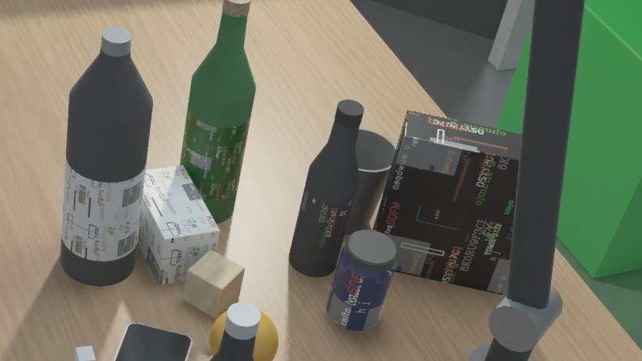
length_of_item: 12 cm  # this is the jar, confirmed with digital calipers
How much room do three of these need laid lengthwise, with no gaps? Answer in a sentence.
That would be 36 cm.
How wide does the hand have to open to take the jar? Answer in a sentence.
The jar has a width of 6 cm.
